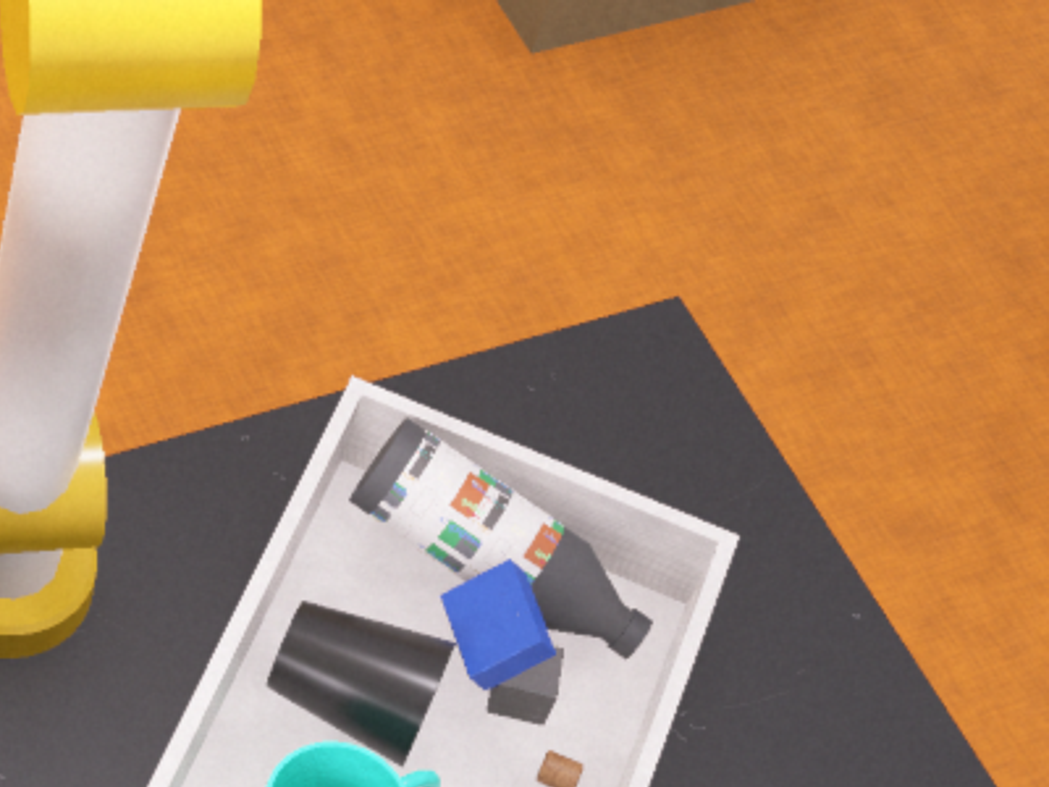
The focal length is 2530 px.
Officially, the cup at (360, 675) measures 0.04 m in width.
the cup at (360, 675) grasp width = 0.04 m
